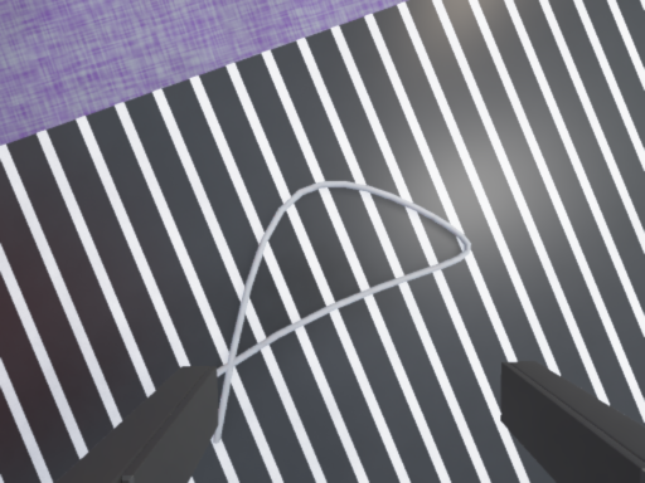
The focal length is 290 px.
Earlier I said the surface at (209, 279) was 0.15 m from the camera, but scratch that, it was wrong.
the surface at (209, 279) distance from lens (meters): 0.16
